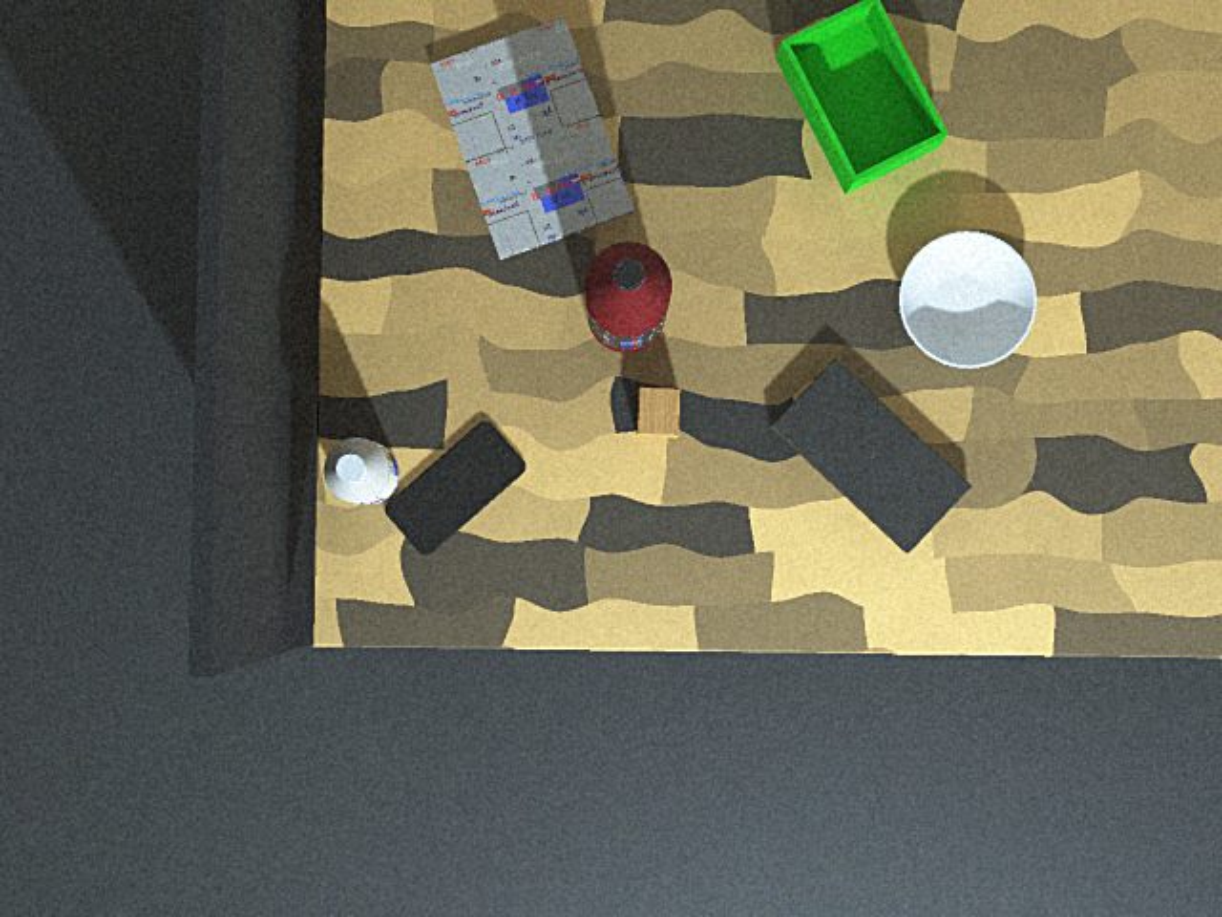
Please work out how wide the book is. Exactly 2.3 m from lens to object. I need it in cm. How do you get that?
Depth = 230.0 cm (from the question)
Edges: (467, 161), (598, 114)
Size in pixels = sqrt((598 - 467)^2 + (161 - 114)^2) = 139 px
Focal length: about 1850 px
Real size = depth * size in pixels / focal length = 230.0 * 139 / 1850 = 17.3 cm
